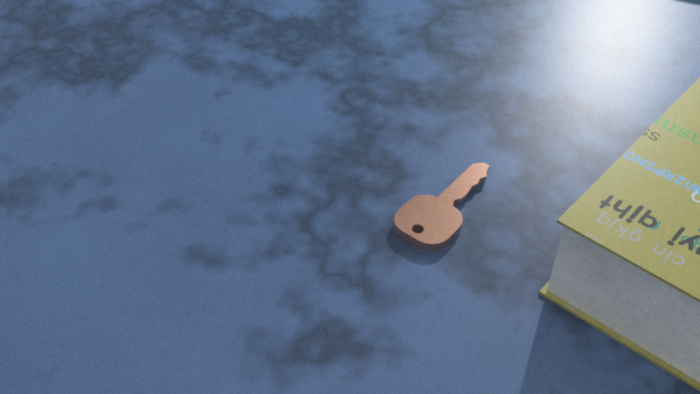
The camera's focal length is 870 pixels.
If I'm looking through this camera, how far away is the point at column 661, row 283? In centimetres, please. 23.5 centimetres
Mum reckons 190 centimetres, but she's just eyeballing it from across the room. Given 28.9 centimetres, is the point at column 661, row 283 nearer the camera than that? yes
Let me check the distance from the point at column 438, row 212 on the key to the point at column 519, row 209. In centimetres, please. 2.9 centimetres
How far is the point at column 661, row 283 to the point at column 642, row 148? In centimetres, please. 5.1 centimetres
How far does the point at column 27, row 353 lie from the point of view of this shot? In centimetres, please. 25.1 centimetres
